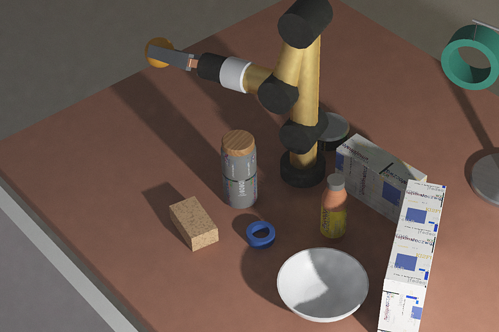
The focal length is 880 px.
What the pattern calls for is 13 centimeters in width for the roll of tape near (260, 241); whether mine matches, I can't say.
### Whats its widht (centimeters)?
5 centimeters.

